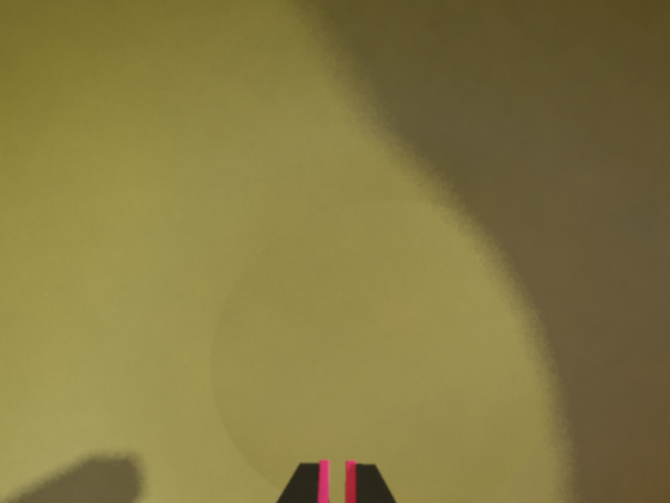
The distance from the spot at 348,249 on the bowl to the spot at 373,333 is 2 cm.
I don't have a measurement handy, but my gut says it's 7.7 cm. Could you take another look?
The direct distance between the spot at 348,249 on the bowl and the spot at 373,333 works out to 2 cm.
